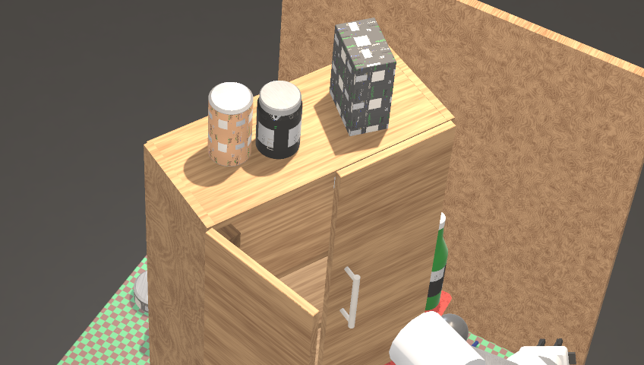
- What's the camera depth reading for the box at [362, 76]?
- 2.6 meters
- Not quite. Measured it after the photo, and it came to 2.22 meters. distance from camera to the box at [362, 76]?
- 2.22 meters
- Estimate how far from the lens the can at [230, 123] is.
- 2.19 meters
